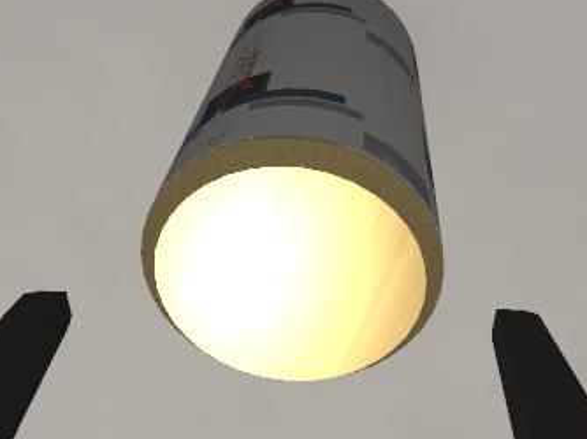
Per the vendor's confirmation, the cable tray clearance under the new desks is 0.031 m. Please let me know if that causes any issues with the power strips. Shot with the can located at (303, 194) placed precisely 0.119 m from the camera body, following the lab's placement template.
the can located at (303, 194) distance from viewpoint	0.119 m.
